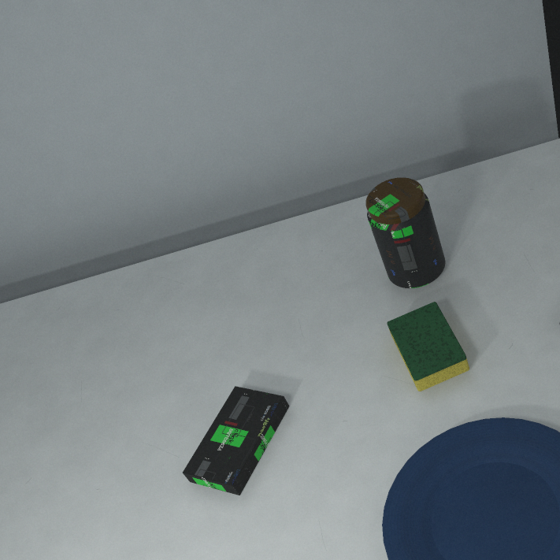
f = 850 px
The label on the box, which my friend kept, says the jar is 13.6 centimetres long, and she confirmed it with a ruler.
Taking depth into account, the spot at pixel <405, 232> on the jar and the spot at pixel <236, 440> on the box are 30.7 centimetres apart.
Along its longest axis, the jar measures 13.6 centimetres.
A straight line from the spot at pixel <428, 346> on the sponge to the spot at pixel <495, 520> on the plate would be 22.4 centimetres long.
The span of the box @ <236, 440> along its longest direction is 12.5 centimetres.
